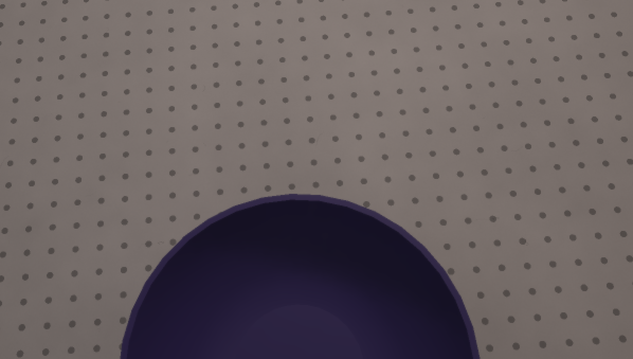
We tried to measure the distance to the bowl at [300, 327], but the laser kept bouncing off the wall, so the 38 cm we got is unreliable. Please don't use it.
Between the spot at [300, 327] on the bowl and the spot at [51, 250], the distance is 14.4 cm.
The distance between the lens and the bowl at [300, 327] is 33.2 cm.
